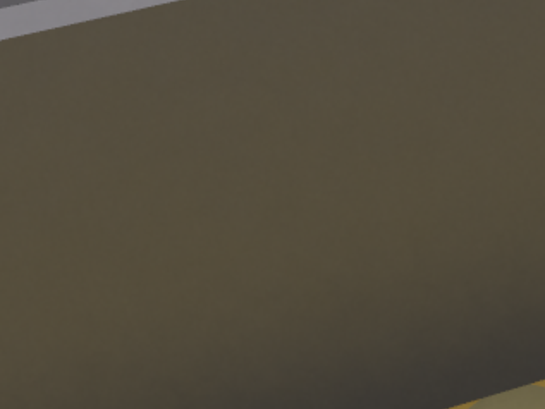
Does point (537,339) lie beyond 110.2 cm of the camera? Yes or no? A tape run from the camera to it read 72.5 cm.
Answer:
no
